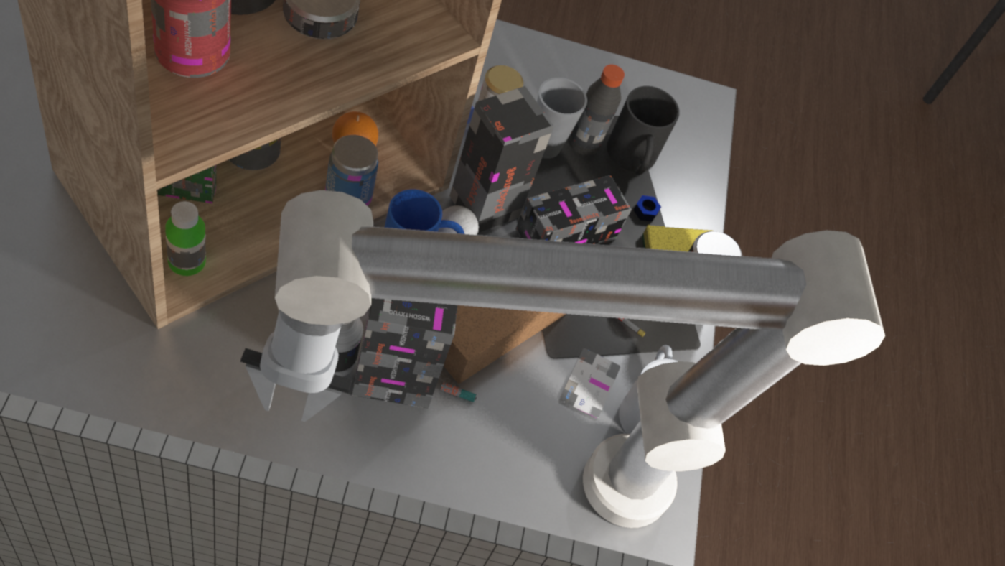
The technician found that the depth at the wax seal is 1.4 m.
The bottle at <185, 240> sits 1.3 m from the camera.
